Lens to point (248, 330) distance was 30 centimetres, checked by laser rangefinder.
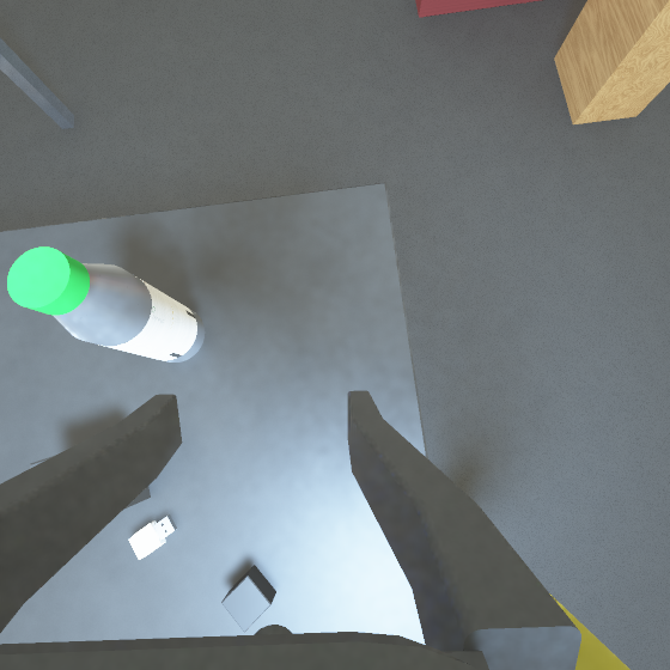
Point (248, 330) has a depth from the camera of 30 centimetres.
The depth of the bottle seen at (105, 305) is 19 centimetres.
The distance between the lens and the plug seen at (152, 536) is 26 centimetres.
